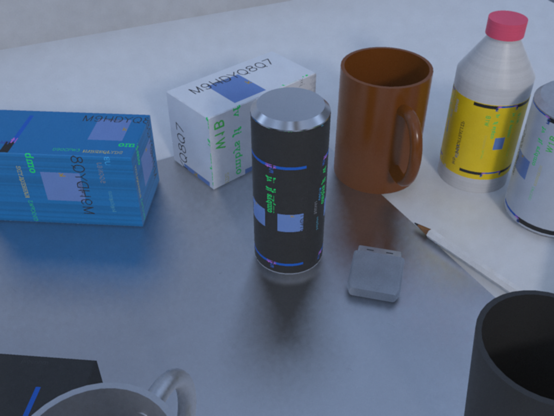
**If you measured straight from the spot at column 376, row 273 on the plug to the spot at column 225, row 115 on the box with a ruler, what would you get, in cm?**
18.2 centimeters

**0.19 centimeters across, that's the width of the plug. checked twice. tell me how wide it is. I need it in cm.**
About 3.8 centimeters, going by the photo. Is 0.19 centimeters a typo?

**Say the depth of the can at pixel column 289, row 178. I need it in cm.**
42.1 centimeters

